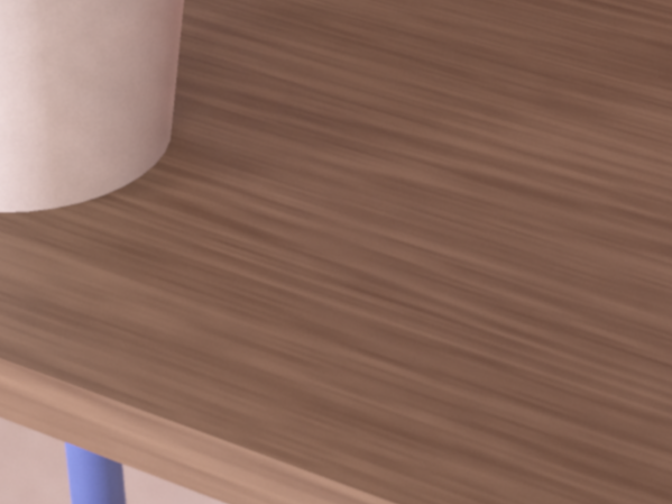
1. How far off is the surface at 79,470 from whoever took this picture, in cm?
76.3 centimetres.
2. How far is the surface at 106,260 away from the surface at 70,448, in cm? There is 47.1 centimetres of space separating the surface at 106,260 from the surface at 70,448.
47.1 centimetres.
